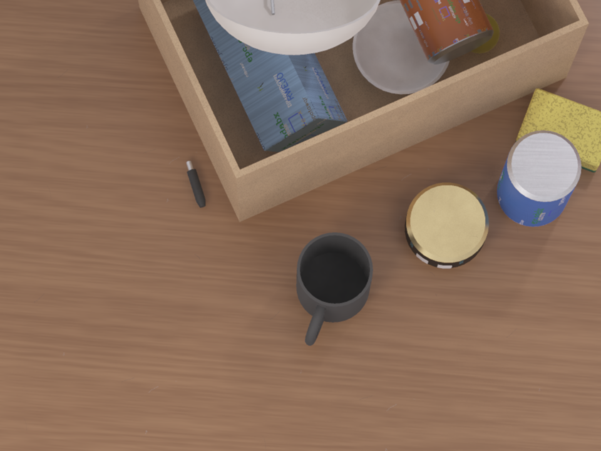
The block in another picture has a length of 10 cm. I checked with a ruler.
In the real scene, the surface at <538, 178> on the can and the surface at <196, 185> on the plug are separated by 36 cm, point to point.
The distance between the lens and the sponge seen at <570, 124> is 222 cm.
